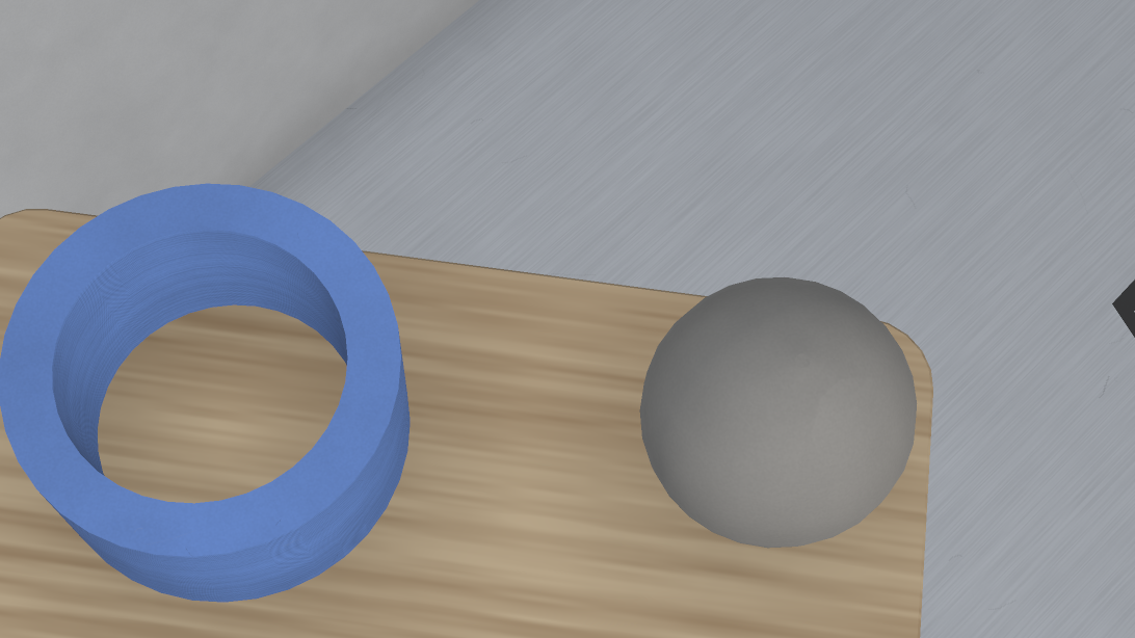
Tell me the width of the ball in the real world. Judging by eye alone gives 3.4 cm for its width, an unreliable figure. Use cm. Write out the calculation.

Depth: about 38.2 cm
Edges: (640, 412), (916, 412)
Size in pixels = 916 - 640 = 276 px
Focal length: about 1510 px
Real size = depth * size in pixels / focal length = 38.2 * 276 / 1510 = 7.0 cm
